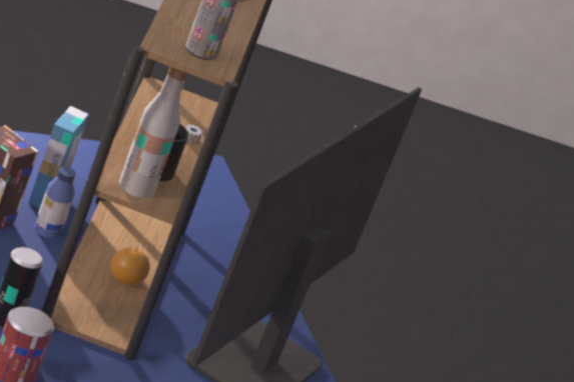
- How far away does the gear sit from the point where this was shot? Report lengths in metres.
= 4.13
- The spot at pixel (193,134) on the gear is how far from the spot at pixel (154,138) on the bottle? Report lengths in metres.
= 0.25
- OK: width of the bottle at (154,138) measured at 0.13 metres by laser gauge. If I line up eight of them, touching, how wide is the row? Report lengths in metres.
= 1.04
